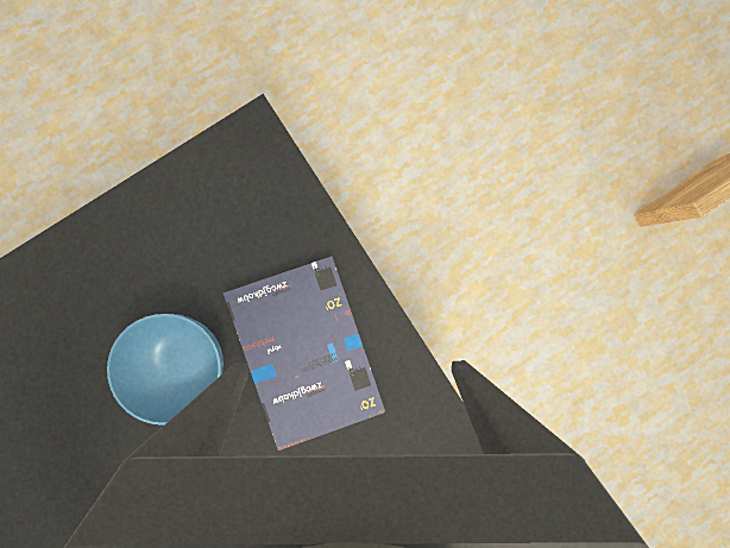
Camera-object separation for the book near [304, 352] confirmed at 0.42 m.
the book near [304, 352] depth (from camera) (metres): 0.42
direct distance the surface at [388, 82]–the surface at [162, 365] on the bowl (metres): 1.23
